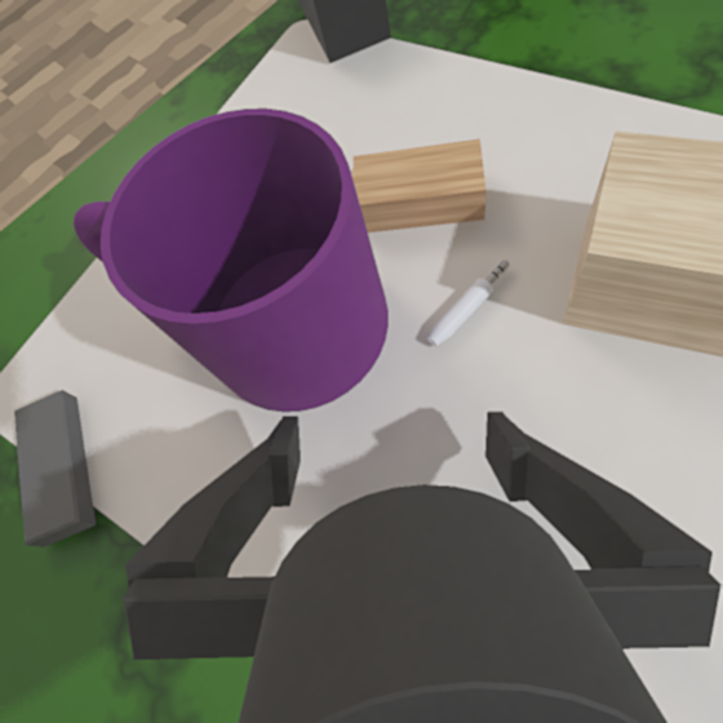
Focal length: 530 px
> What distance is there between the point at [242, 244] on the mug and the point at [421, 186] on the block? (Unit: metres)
0.081 m
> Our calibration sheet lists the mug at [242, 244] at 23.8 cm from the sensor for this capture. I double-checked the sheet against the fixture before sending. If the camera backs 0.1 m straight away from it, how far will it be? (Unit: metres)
0.338 m
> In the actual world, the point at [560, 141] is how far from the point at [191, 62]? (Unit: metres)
1.568 m
